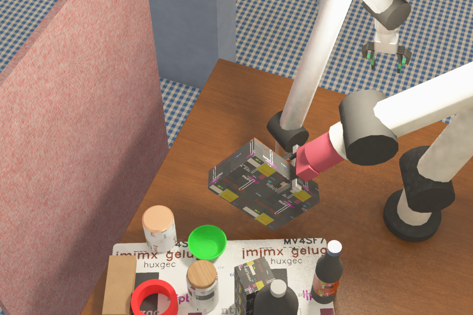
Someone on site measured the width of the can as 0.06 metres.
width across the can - 0.06 metres
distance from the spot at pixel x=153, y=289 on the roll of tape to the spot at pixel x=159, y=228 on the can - 0.12 metres
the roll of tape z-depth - 1.34 metres
